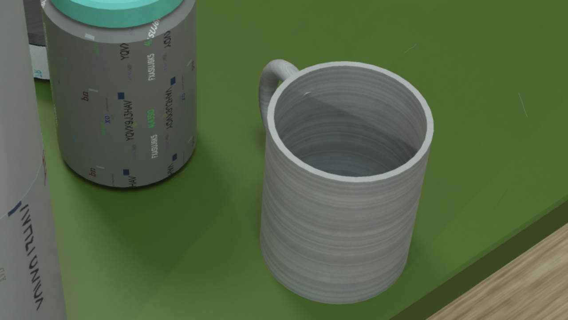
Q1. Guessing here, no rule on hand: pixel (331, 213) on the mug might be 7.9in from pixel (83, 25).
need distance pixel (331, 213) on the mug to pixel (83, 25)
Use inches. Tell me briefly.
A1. Straight-line distance, pixel (331, 213) on the mug to pixel (83, 25): 5.7in.

